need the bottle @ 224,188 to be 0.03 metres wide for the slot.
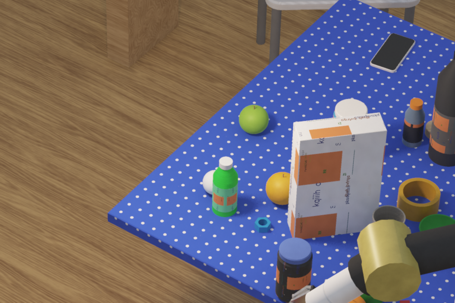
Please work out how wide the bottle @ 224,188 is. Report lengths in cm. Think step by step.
Depth ≈ 403.5 cm
Opposite edges: (212, 186), (237, 187)
Size in the image = √((237 − 212)² + (187 − 186)²) = 25 px
Focal length ≈ 1800 px
Real size = depth × size in the image / focal length = 403.5 × 25 / 1800 = 5.6 cm
